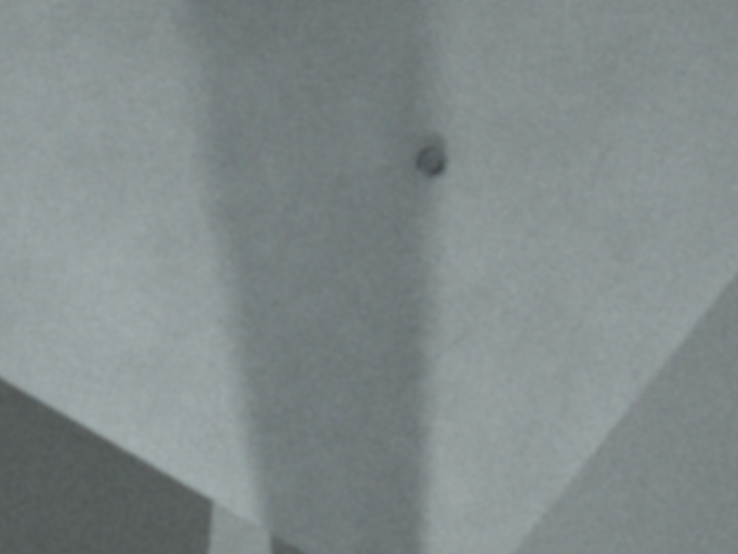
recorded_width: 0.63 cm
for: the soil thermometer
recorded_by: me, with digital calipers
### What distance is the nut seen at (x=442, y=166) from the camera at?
The range from the camera to the nut seen at (x=442, y=166) is 41.8 cm.

